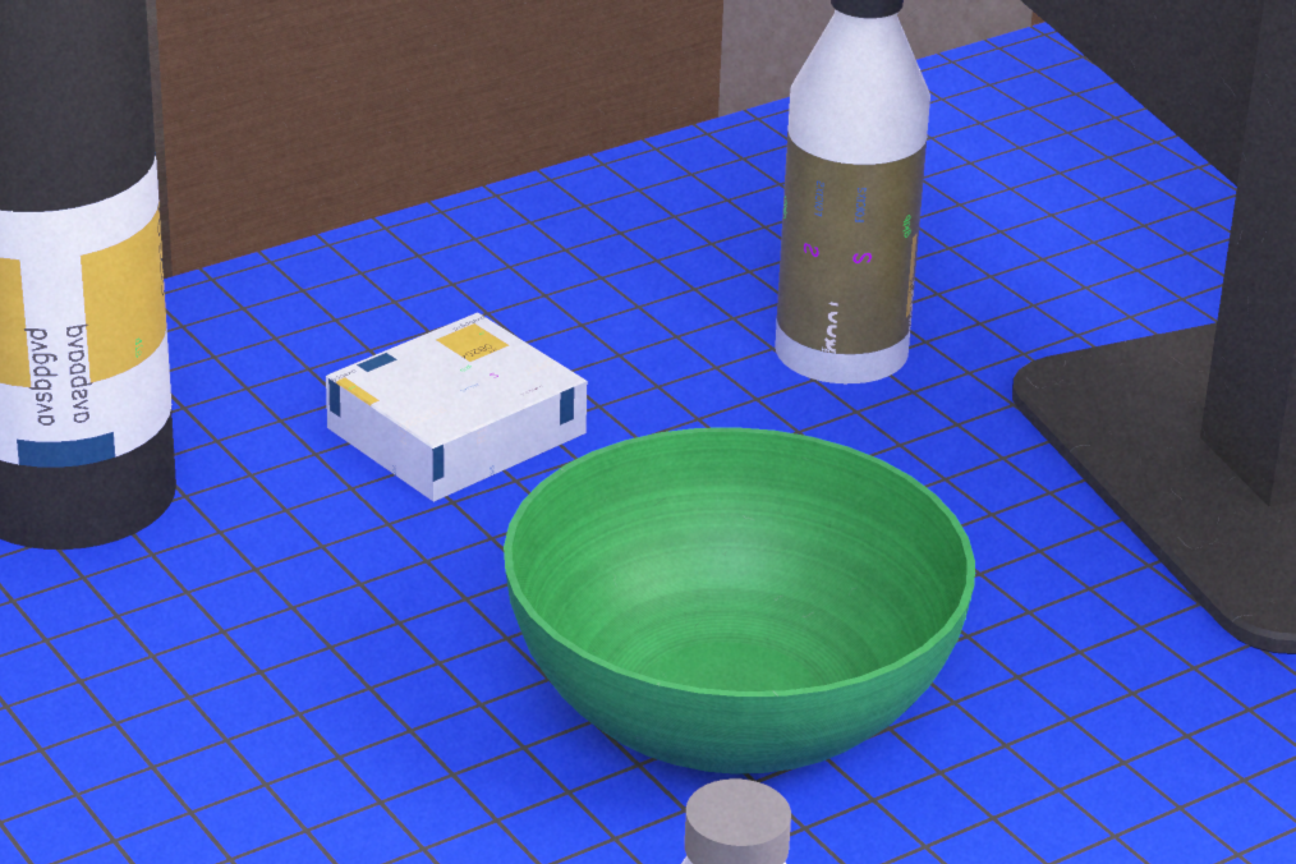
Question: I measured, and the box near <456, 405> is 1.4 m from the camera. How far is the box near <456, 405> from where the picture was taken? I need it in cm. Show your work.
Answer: Distance from the camera = 140.0 cm (given)
No estimate is needed, so the answer is 140.0 cm.
